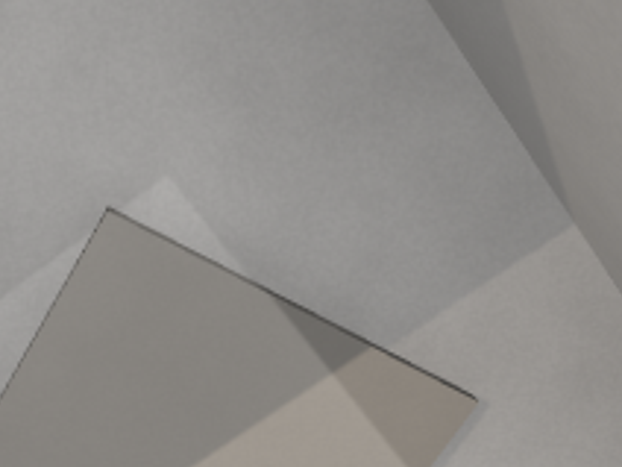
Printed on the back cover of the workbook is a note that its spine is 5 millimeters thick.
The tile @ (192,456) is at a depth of 147 millimeters.
